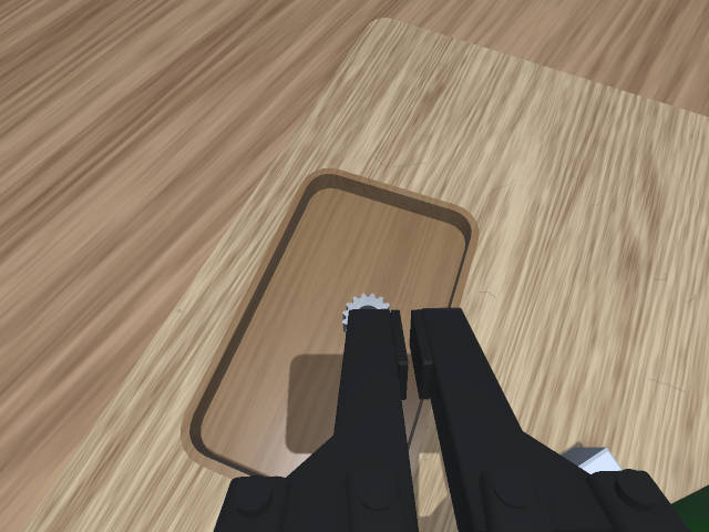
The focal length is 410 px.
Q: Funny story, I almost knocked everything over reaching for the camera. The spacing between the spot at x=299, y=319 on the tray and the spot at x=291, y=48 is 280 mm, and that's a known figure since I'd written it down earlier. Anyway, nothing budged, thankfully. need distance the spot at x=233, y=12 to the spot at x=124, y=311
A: 327 mm
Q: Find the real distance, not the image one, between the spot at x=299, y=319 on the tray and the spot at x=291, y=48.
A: 280 mm
